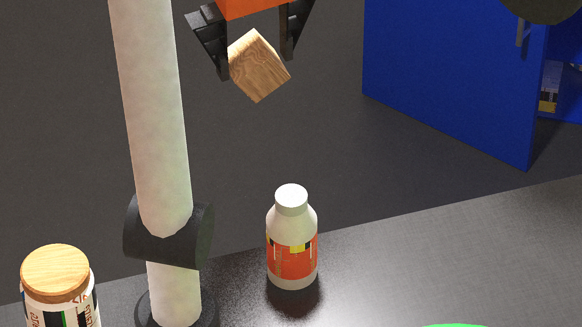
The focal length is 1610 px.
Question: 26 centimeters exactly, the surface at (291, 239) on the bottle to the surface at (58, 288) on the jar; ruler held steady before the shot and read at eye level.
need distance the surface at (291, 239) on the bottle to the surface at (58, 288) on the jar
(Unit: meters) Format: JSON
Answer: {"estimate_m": 0.26}

